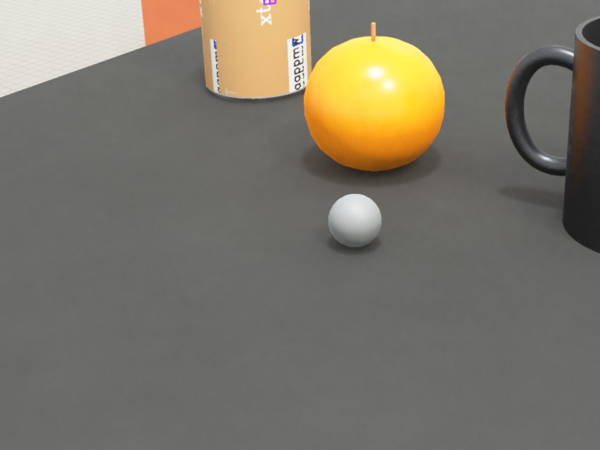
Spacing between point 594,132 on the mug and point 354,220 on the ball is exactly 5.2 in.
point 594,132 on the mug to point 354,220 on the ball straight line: 5.2 in
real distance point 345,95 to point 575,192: 5.8 in
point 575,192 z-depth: 24.4 in
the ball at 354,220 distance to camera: 24.2 in
